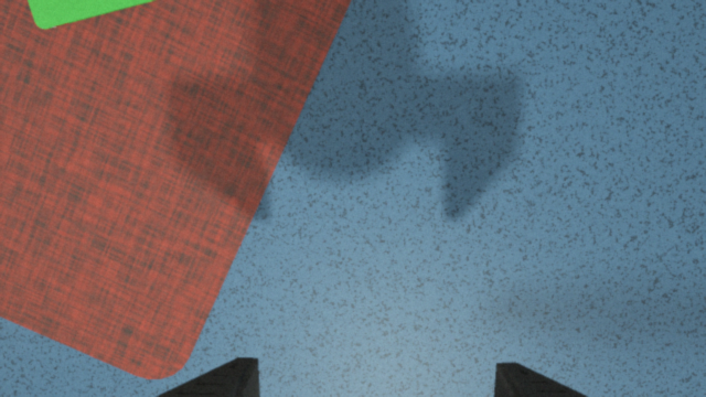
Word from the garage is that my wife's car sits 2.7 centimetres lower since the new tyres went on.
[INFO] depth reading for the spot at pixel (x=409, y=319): 17.3 centimetres
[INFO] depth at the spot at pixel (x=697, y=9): 15.3 centimetres
